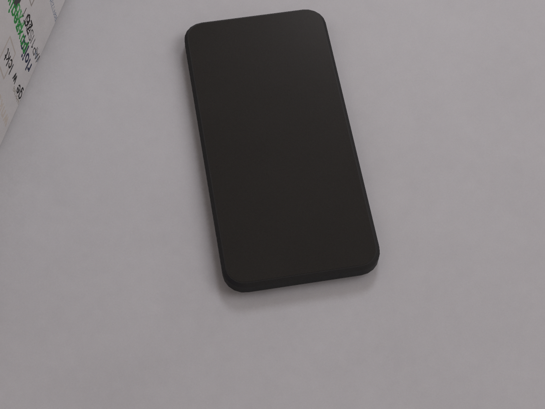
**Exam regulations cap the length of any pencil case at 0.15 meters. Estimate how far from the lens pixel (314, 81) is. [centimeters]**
56.1 cm

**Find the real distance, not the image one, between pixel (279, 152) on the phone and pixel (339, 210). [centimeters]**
4.2 cm

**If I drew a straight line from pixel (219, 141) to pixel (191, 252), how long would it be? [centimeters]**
5.7 cm

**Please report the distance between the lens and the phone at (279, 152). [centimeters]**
54.1 cm

